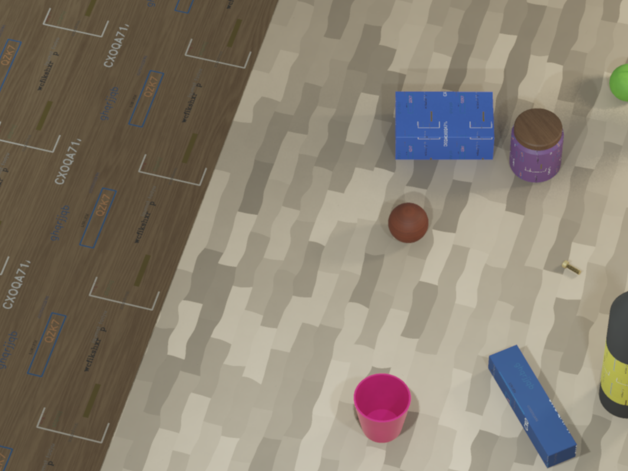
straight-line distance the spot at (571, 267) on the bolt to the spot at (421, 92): 1.3 feet.
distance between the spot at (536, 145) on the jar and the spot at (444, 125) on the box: 0.6 feet.
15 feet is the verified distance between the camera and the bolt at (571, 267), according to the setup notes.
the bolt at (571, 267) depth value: 15 feet.
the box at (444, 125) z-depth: 15.3 feet.
